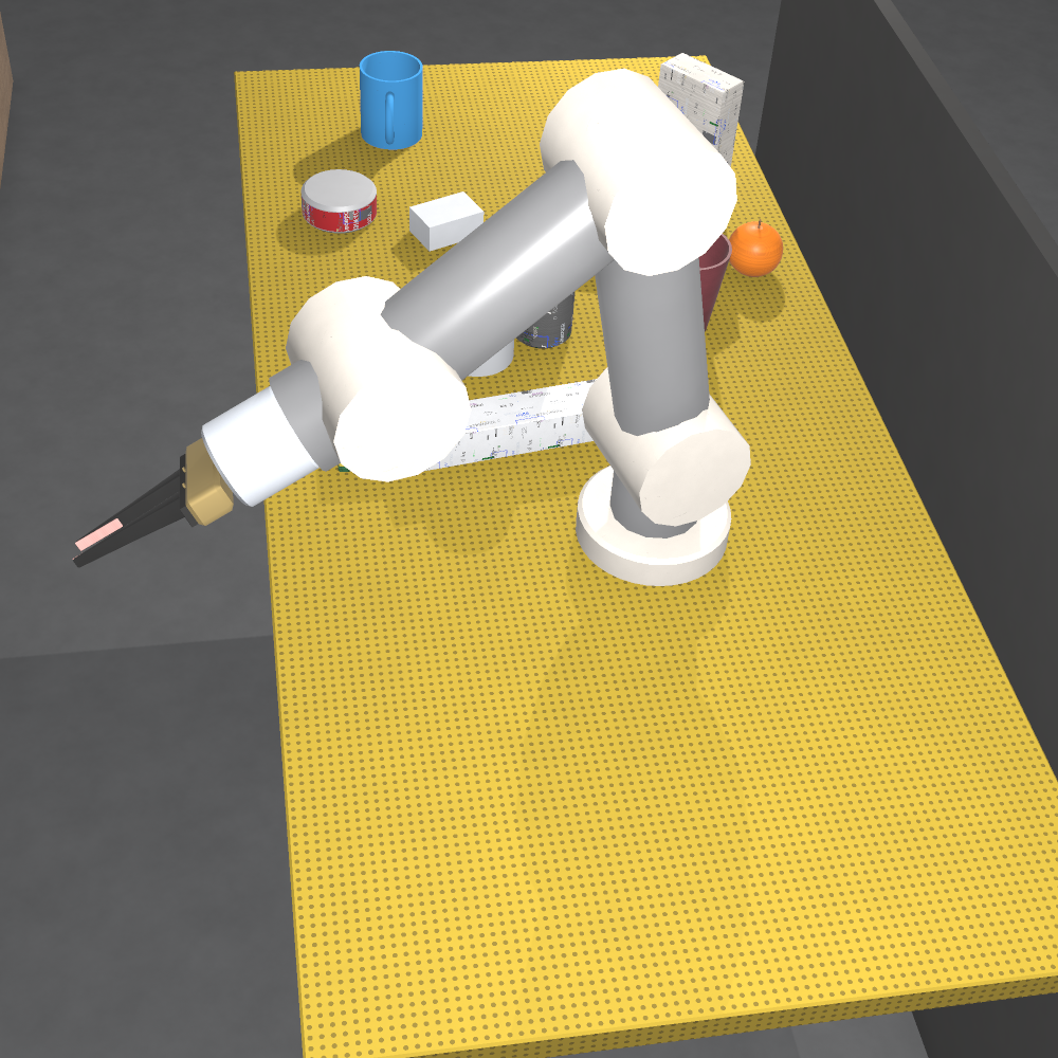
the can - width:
0.08 m
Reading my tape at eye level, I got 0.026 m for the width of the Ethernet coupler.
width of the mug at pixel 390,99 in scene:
0.07 m
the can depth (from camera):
1.82 m
